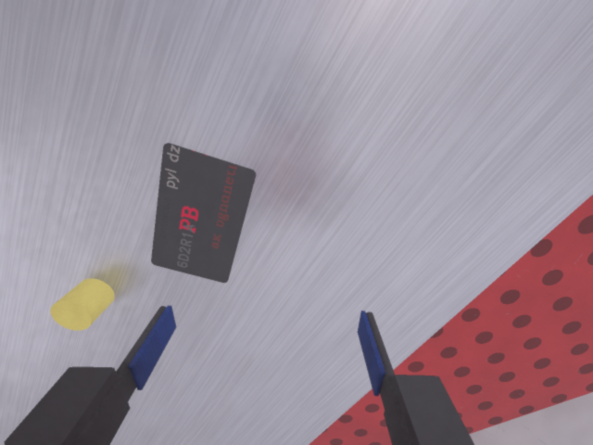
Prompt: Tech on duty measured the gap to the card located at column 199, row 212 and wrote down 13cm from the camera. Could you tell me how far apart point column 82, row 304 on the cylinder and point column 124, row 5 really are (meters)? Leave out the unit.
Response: 0.138

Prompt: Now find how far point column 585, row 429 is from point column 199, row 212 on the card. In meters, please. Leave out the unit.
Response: 0.438

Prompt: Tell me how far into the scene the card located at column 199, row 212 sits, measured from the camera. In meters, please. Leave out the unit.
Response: 0.13

